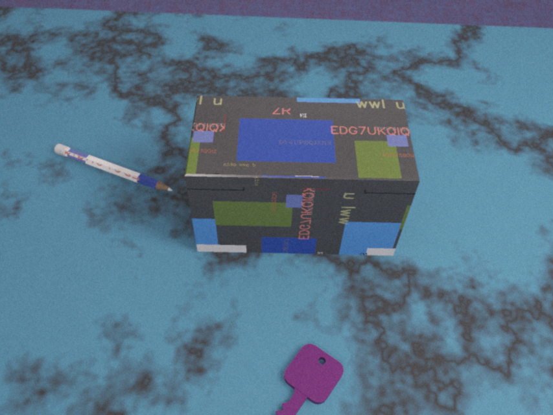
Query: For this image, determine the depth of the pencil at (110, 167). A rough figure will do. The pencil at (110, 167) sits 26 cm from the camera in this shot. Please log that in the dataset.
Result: 26 cm
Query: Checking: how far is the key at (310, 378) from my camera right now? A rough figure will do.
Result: about 20 cm
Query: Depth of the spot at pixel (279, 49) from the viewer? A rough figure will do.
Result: about 33 cm
